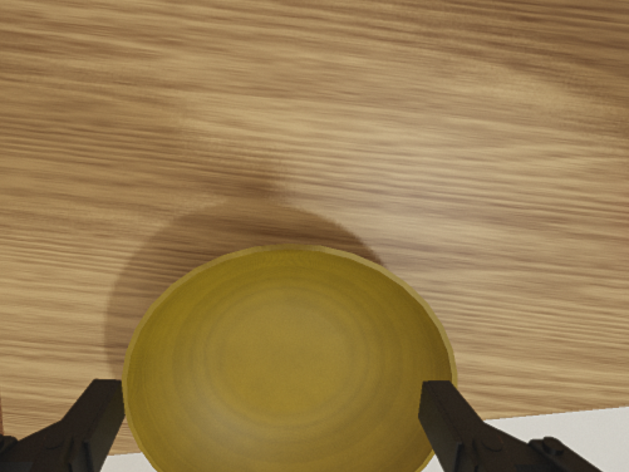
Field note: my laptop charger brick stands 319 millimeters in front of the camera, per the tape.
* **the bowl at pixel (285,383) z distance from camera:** 276 millimeters
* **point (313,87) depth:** 225 millimeters
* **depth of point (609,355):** 298 millimeters
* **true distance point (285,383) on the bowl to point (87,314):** 136 millimeters
